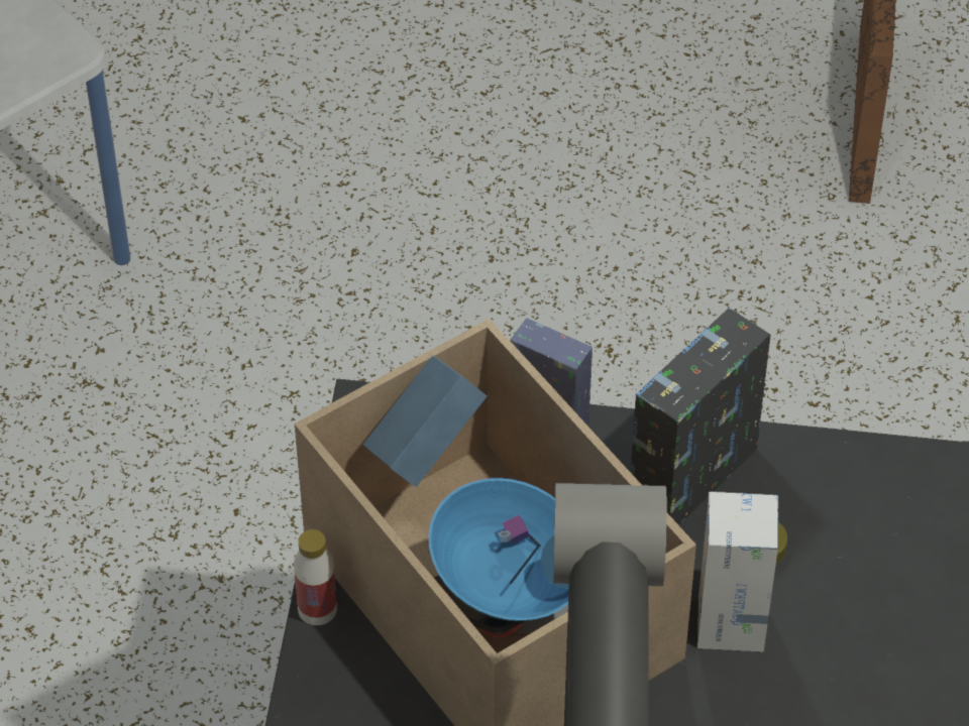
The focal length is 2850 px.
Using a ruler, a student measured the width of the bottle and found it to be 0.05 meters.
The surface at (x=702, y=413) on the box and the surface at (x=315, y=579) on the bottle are 0.55 meters apart.
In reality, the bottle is 0.05 meters wide.
